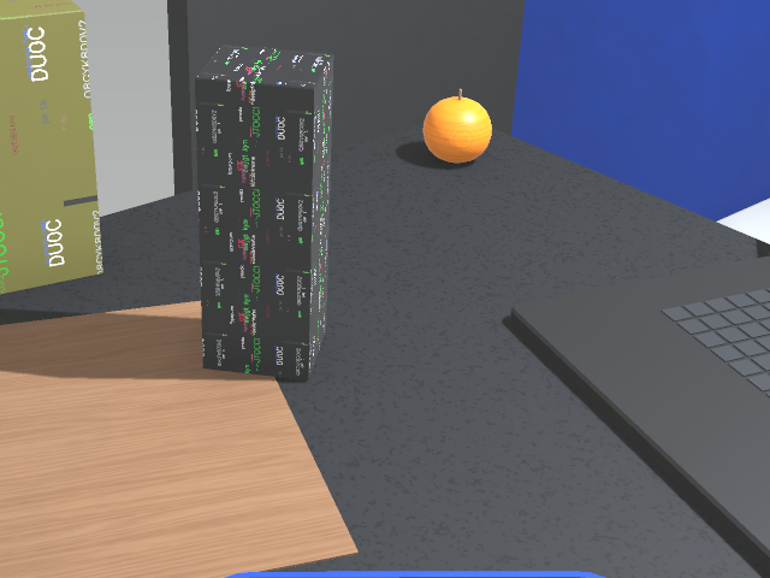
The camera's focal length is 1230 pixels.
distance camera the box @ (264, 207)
742 mm
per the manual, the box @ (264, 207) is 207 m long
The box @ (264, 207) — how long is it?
Roughly 207 mm. The 207 m figure must have the wrong number or unit.
